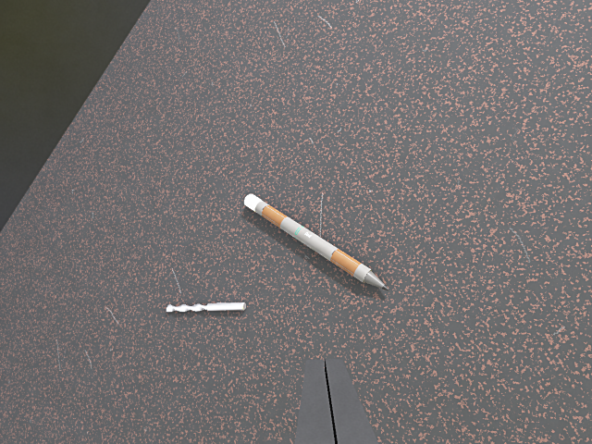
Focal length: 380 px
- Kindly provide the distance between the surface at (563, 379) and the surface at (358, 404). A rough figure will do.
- 0.12 meters
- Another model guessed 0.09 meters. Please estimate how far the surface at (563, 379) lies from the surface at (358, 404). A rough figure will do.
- 0.12 meters
